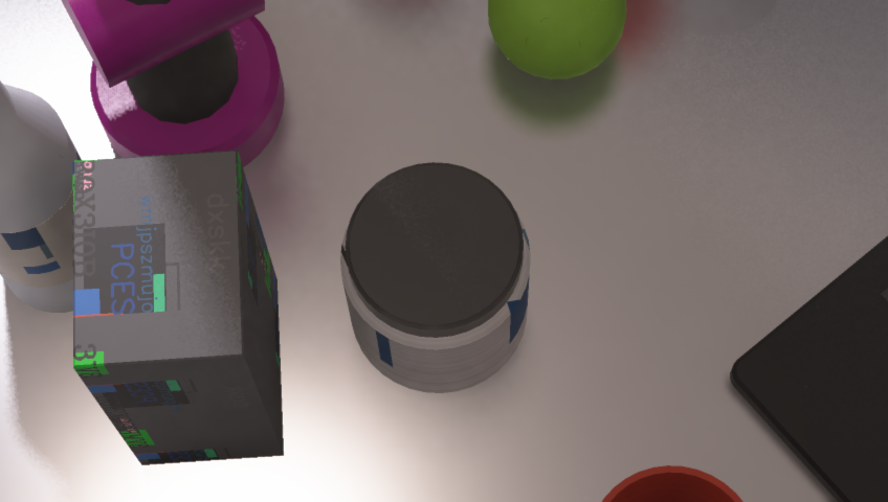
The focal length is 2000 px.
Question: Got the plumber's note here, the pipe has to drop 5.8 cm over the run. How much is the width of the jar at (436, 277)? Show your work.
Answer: Distance ≈ 90.0 cm
Edges: (342, 277), (529, 277)
Apparent size = 529 - 342 = 187 px
True size = distance · apparent size / focal length = 90.0 · 187 / 2000 = 8.4 cm
